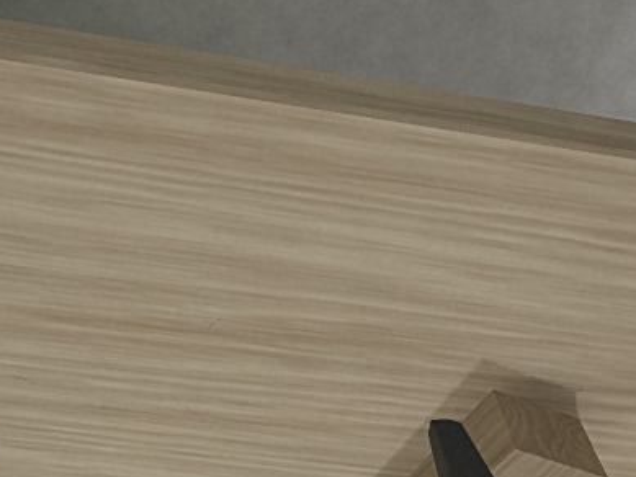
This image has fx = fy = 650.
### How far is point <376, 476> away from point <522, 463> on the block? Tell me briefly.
approx 0.075 m

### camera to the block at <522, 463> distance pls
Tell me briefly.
Maybe 0.253 m.

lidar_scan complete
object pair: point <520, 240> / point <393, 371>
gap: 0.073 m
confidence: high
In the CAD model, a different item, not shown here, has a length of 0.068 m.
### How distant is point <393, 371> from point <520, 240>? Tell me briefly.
It comes to 0.073 m.

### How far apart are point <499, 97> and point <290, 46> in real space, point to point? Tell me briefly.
Straight line: 0.37 m.

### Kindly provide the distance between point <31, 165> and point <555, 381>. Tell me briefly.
0.216 m

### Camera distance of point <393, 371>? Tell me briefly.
Depth: 0.265 m.

